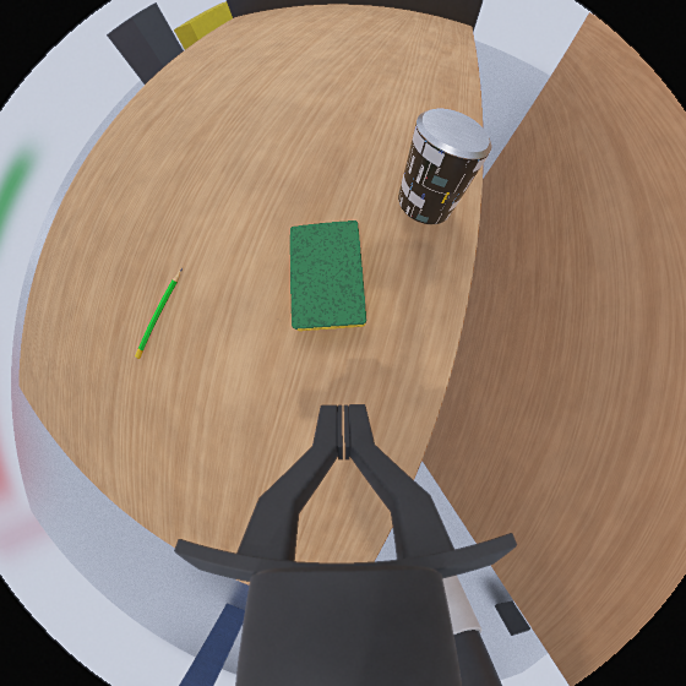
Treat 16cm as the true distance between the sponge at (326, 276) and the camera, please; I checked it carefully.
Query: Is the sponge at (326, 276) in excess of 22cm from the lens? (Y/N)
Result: N
